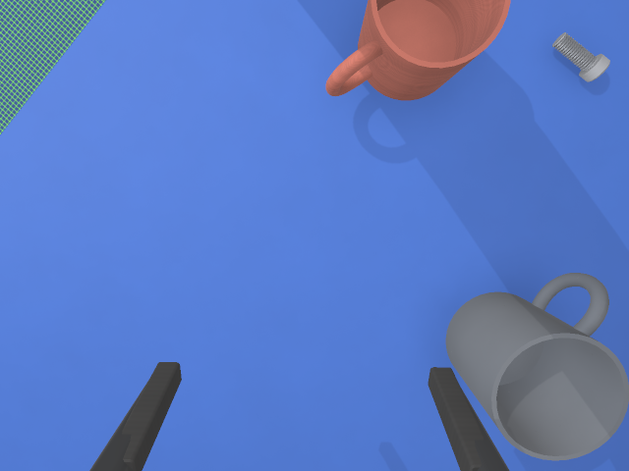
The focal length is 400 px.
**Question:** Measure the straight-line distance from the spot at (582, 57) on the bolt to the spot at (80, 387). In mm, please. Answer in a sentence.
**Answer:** It's about 484 millimeters.

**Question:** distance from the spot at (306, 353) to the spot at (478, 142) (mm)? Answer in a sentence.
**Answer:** The distance is about 223 millimeters.

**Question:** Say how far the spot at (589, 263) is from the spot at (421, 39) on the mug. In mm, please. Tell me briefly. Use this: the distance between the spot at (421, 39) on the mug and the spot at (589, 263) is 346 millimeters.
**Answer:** 346 millimeters

